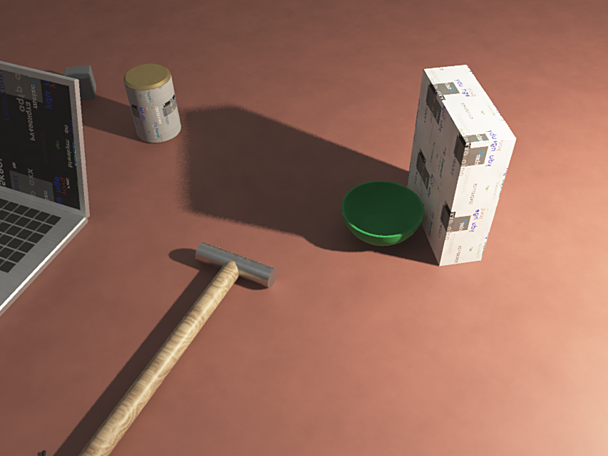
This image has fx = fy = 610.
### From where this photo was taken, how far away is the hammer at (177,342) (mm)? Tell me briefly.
About 712mm.

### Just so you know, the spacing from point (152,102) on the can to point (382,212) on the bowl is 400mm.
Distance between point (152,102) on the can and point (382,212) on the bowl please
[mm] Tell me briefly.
Straight line: 400mm.

